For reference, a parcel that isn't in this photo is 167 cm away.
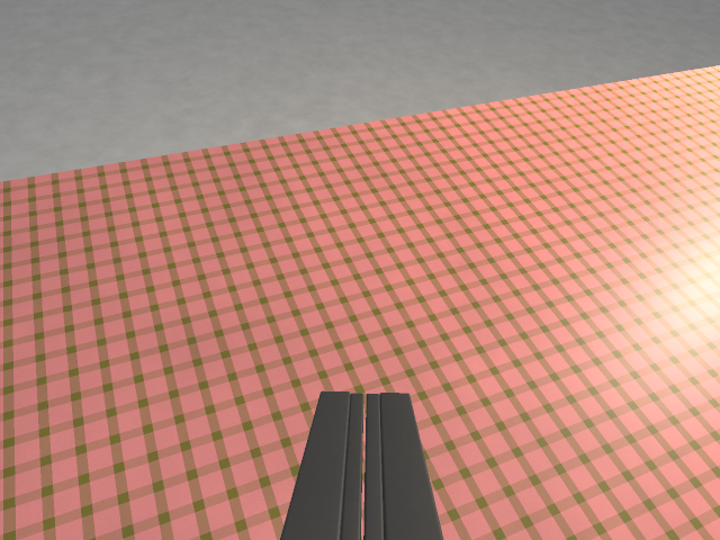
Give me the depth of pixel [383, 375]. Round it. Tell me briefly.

The distance between the lens and pixel [383, 375] is 25 cm.

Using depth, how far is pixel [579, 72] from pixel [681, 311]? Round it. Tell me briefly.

The distance from pixel [579, 72] to pixel [681, 311] is 207 cm.

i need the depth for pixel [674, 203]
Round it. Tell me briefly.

Pixel [674, 203] has a depth from the camera of 36 cm.

